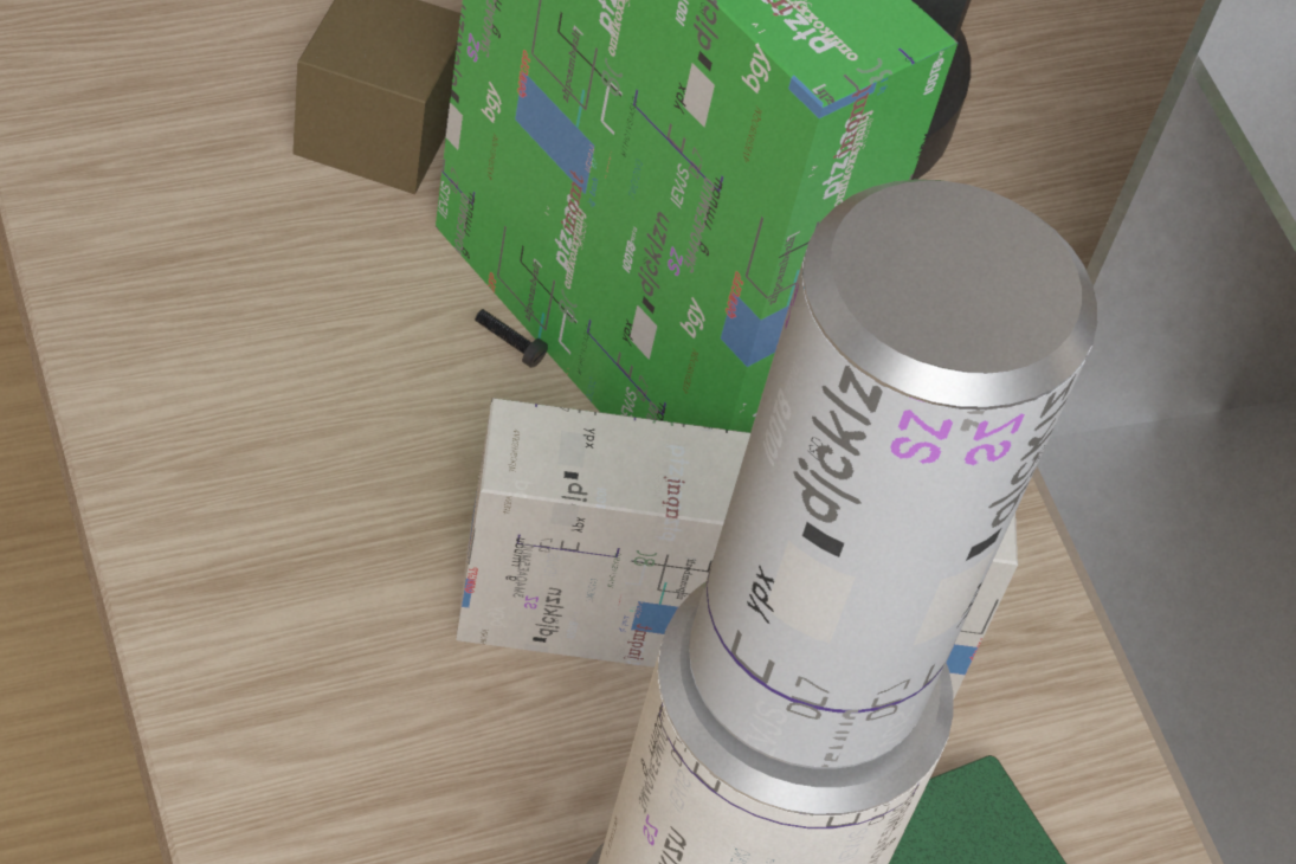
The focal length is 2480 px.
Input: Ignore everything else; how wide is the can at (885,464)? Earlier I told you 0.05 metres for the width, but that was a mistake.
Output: roughly 0.052 metres
